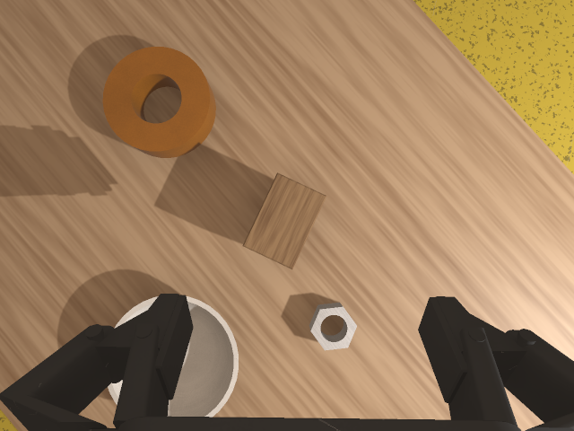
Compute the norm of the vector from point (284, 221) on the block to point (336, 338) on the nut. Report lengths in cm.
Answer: 8.8
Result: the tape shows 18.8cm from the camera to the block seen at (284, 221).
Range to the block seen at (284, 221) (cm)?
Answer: 18.8
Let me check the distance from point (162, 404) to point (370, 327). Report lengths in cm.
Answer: 15.8
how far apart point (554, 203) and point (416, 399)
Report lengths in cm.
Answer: 16.3
